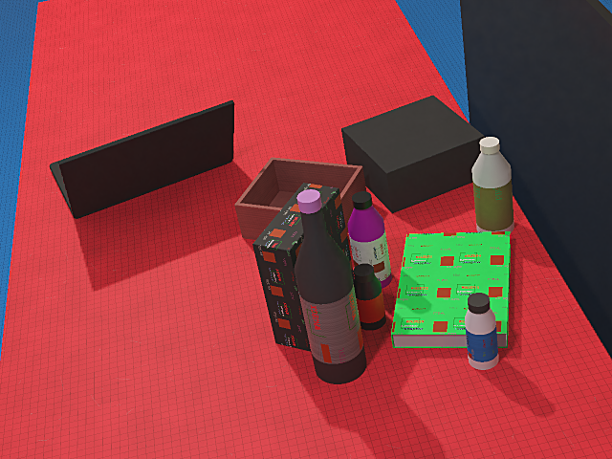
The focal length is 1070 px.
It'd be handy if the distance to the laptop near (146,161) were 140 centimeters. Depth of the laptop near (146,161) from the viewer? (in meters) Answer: 1.92 metres
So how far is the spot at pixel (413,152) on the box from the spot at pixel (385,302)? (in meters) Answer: 0.31 metres
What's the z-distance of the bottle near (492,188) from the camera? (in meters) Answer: 1.68 metres
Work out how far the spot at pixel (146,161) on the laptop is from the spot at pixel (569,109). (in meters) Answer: 0.96 metres
